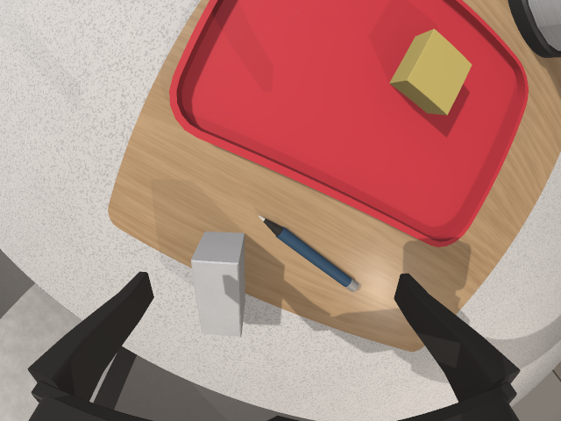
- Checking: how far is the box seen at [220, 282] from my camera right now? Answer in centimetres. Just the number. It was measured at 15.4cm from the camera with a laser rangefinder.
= 15.4
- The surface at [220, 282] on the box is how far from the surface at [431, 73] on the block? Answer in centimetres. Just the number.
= 17.8
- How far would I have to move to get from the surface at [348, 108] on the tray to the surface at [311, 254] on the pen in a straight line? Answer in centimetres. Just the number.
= 10.2
